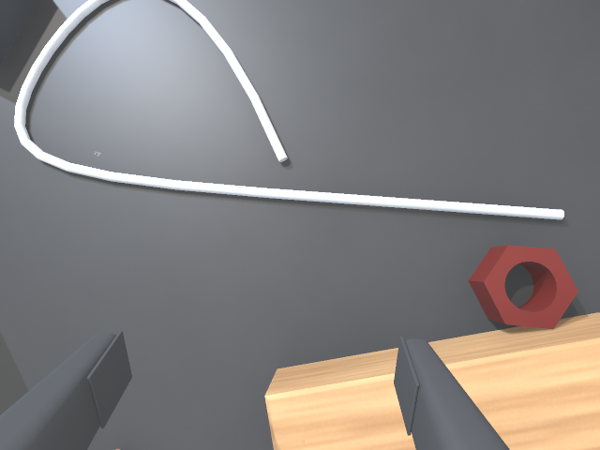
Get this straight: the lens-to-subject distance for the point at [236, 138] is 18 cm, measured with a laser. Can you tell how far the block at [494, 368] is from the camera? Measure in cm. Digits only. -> 12.6
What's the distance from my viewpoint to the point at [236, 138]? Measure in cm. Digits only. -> 18
